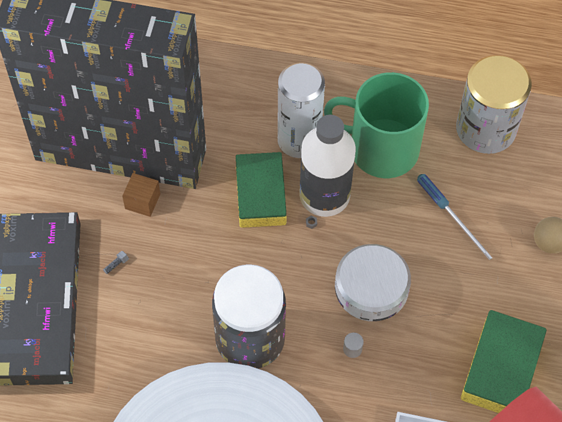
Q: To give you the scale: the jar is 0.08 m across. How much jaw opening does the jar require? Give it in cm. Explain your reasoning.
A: Real size = 8.0 cm (your figure)
So the width is 8.0 cm.
